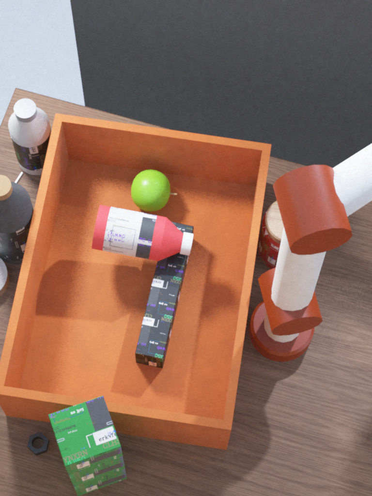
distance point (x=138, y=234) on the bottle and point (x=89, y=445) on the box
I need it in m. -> 0.32
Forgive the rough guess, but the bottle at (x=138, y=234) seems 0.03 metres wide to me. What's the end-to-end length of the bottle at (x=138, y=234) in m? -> 0.13
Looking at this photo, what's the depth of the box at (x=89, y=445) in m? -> 1.31
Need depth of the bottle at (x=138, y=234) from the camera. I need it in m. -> 1.51
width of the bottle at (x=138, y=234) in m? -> 0.06
